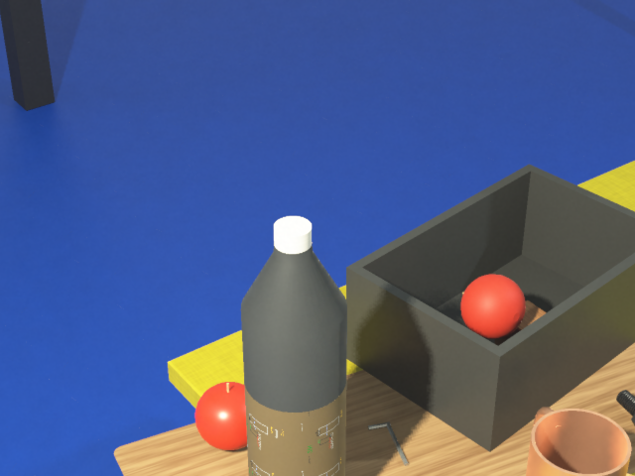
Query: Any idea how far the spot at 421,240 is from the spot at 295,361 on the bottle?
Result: 14.2 inches
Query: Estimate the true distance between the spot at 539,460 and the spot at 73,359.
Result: 59.7 inches
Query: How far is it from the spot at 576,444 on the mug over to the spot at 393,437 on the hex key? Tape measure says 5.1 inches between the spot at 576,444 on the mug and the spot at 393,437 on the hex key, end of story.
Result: 5.1 inches
